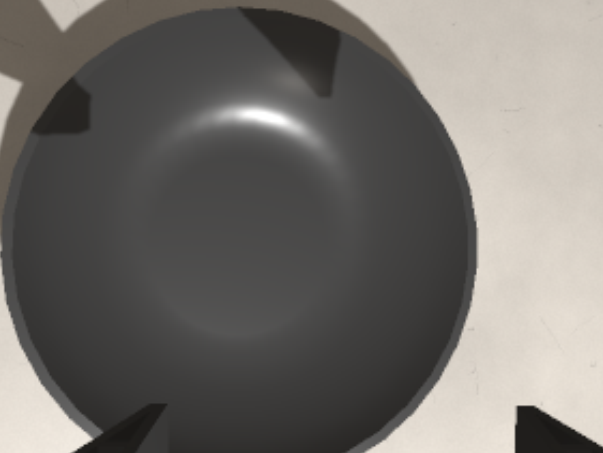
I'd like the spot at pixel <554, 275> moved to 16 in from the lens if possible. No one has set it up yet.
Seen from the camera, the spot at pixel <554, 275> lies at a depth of 12.7 in.
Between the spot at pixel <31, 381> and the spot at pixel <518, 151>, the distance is 7 in.
